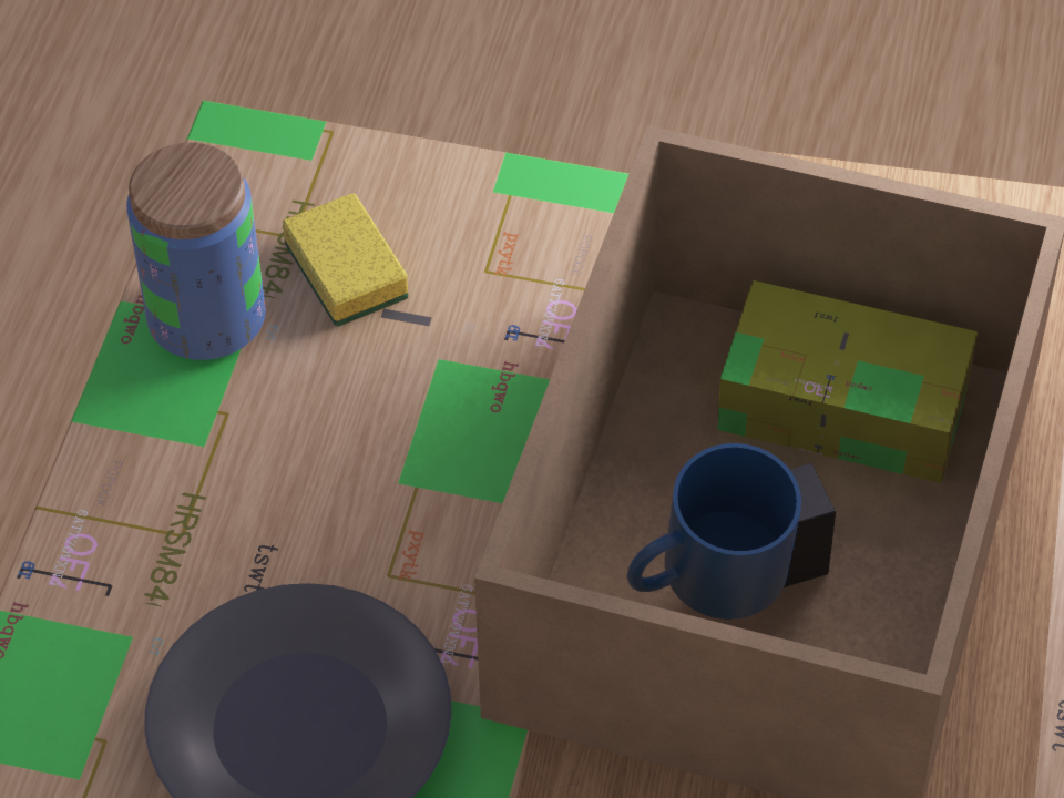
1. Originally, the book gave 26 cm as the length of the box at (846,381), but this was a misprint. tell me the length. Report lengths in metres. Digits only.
0.17
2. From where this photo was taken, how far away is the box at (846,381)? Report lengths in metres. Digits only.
2.13
